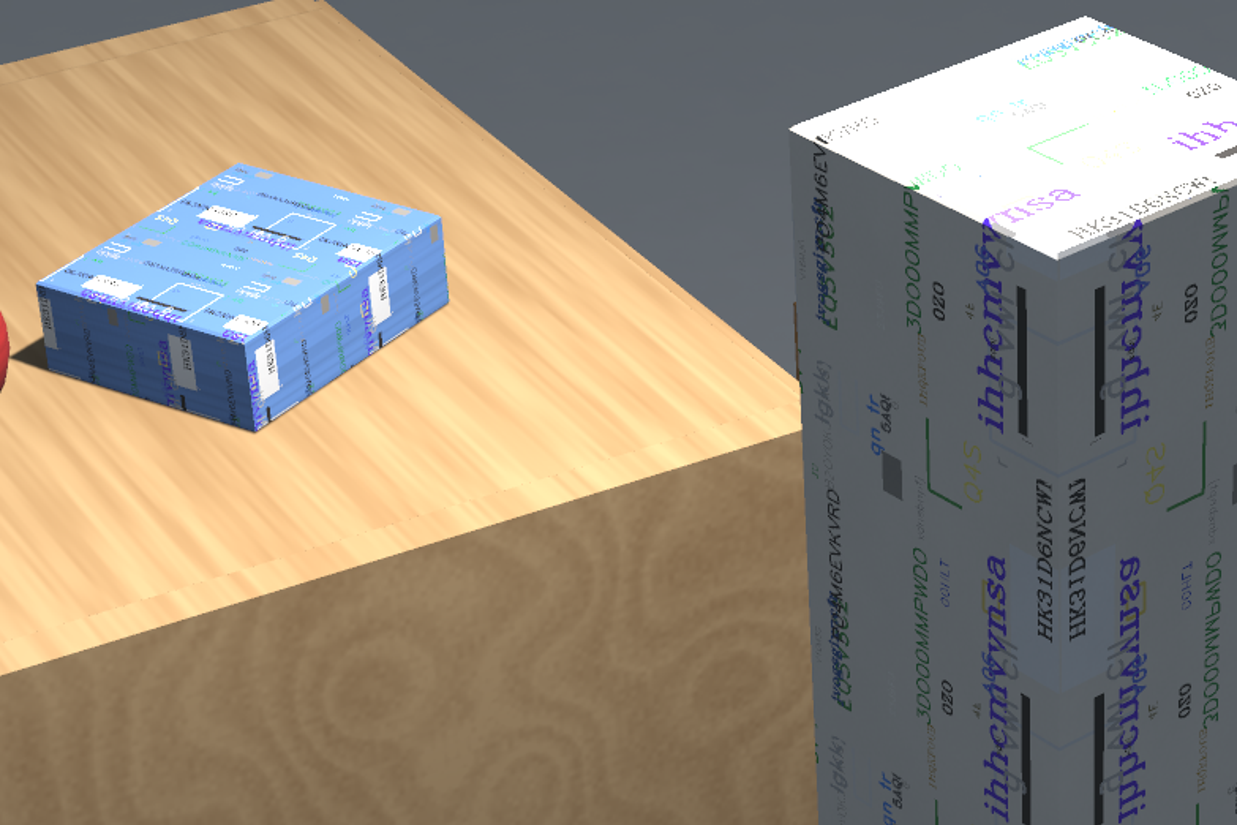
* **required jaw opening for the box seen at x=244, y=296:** 10.3 cm
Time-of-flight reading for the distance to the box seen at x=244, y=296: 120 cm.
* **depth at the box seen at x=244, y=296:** 120 cm
